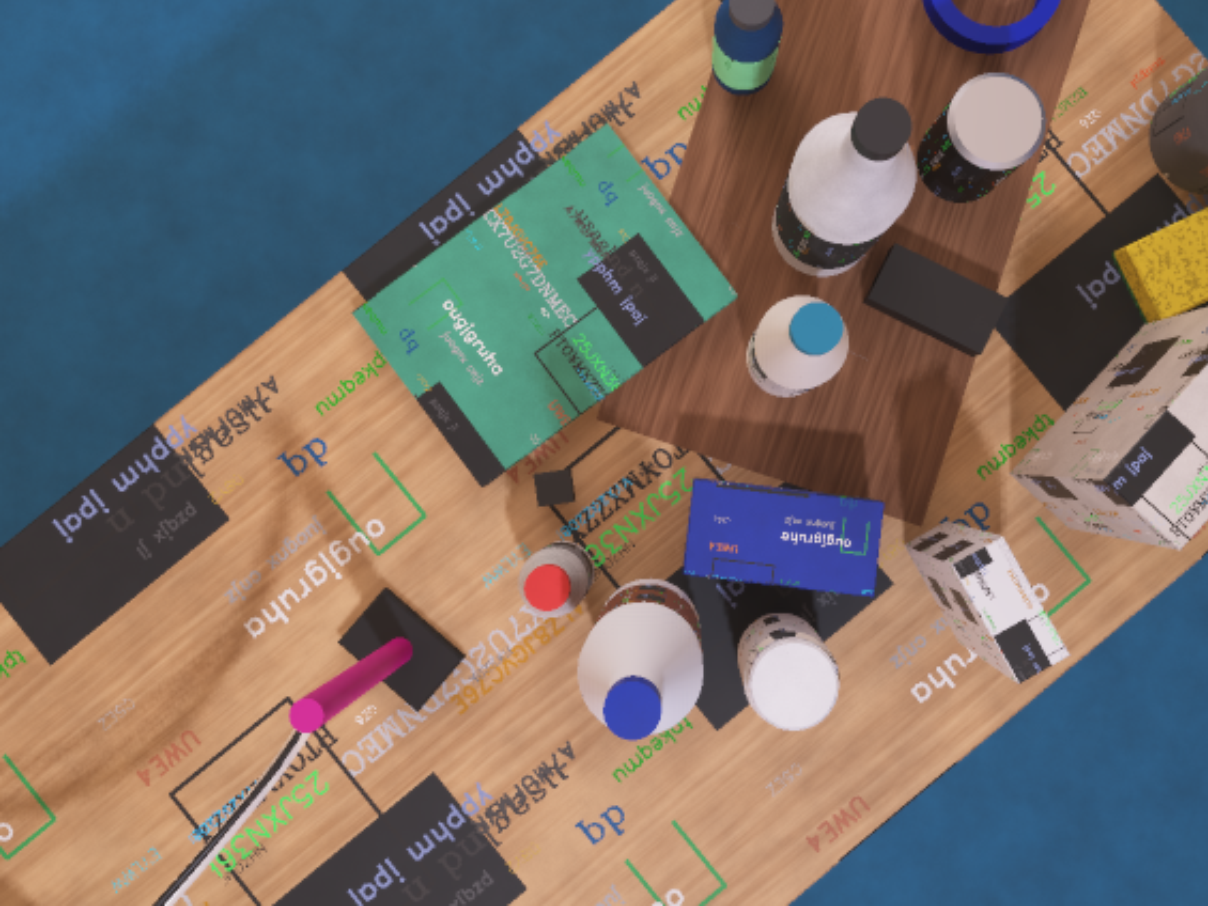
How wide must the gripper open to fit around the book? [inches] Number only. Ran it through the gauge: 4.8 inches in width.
4.8
